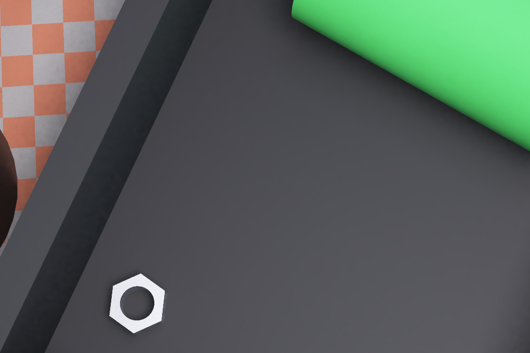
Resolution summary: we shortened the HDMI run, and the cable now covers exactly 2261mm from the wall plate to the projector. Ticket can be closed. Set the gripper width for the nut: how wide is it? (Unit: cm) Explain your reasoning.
Distance ≈ 61.8 cm
Endpoints: (113, 286), (164, 323)
Size in the image = √((164 − 113)² + (323 − 286)²) = 63 px
Focal length ≈ 1670 px
True size = distance × size in the image / focal length = 61.8 × 63 / 1670 = 2.3 cm
